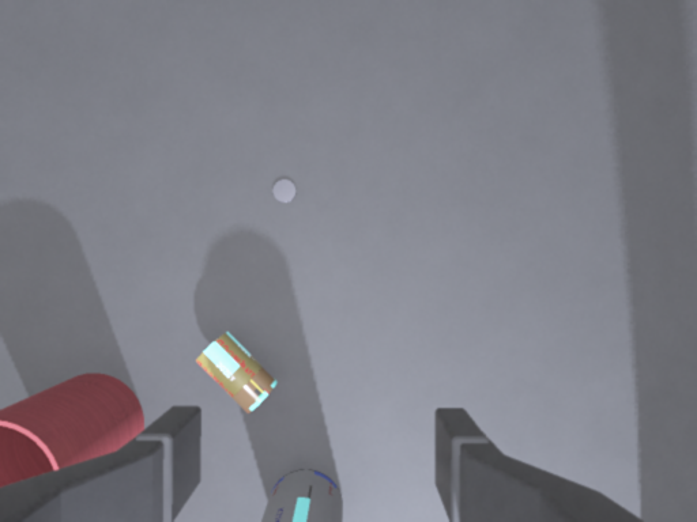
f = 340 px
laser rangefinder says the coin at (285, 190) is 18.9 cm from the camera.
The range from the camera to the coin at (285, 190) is 18.9 cm.
